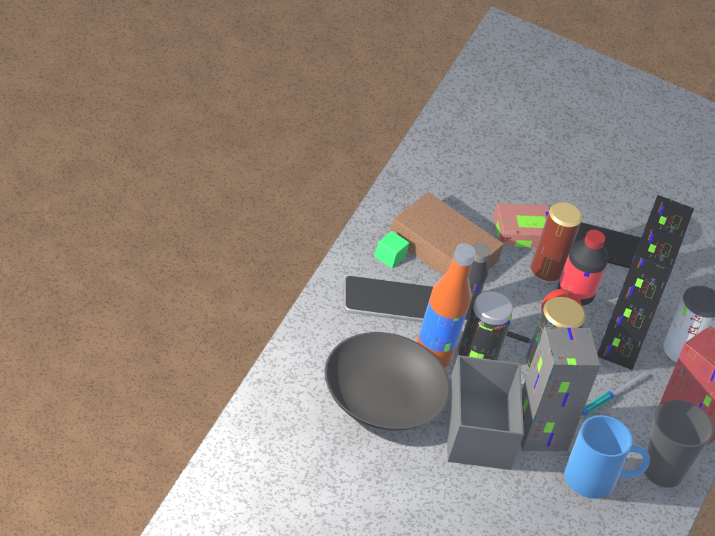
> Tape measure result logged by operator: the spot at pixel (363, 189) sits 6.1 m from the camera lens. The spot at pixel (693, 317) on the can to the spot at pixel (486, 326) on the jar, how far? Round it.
0.4 m.
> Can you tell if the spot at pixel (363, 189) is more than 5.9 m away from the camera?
Yes.
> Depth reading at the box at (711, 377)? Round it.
4.4 m.
